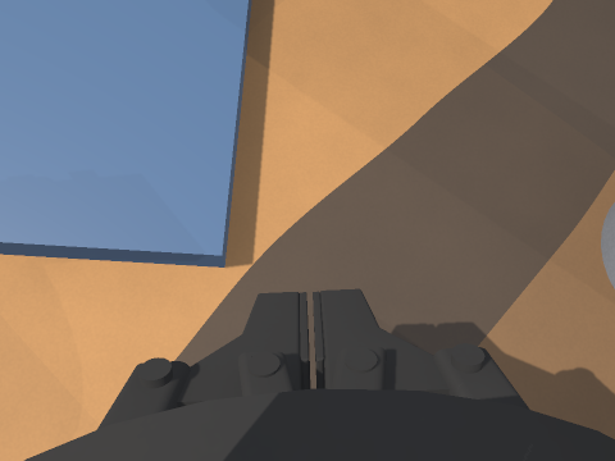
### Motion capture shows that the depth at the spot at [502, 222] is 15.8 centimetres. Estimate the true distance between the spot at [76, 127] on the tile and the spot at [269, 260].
5.9 centimetres

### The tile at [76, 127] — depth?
15 centimetres

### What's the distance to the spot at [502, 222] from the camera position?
15.8 centimetres

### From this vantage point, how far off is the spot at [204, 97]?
15.5 centimetres

